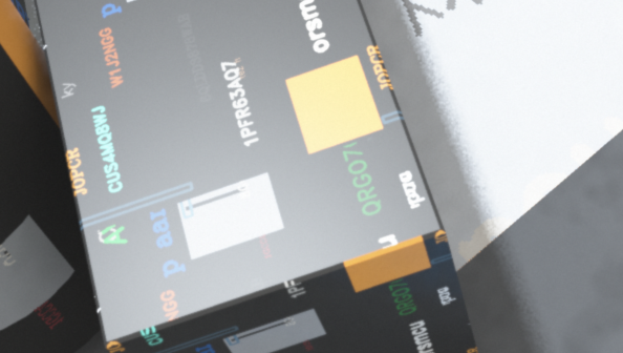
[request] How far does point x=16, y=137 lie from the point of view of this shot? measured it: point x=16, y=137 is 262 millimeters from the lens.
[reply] 262 millimeters
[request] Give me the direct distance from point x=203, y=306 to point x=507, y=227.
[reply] 103 millimeters
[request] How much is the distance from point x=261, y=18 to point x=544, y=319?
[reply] 95 millimeters
